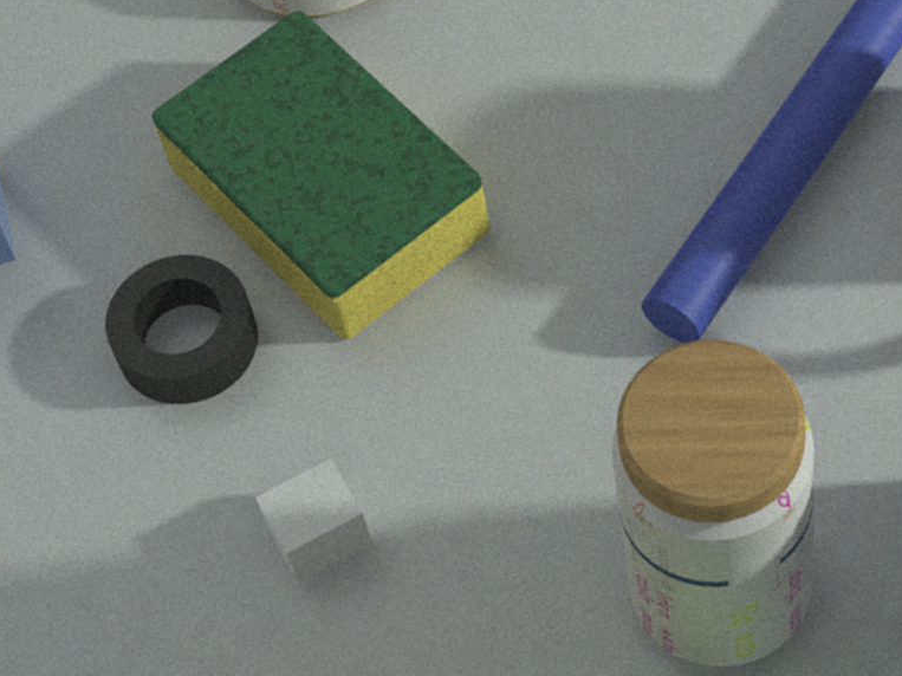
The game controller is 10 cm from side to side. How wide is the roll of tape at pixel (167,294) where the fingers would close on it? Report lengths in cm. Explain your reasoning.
Distance from the camera ≈ 92.9 cm
Opposite edges: (116, 357), (248, 301)
Size in pixels = sqrt((248 - 116)^2 + (357 - 301)^2) = 143 px
Focal length ≈ 2570 px
True size = distance from the camera * size in pixels / focal length = 92.9 * 143 / 2570 = 5.2 cm
